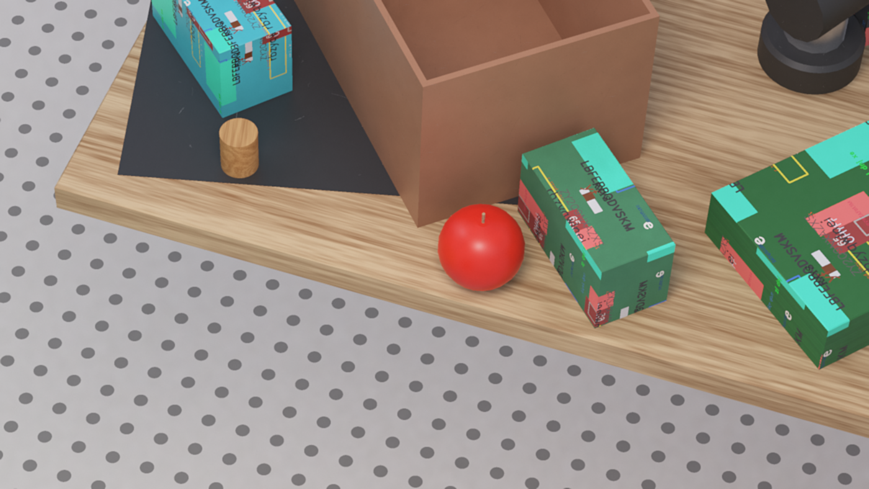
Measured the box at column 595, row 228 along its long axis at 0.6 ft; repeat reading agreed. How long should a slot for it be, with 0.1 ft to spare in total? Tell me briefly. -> Going by the figure you gave, it's 0.7 ft.
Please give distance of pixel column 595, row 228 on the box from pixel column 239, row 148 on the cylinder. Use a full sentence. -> The straight-line distance between pixel column 595, row 228 on the box and pixel column 239, row 148 on the cylinder is 1.2 ft.
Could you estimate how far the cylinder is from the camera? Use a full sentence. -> In camera coordinates, the cylinder has a depth of 8.6 ft.
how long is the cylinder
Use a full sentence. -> The true length of the cylinder, not its pixel size, is 0.2 ft.
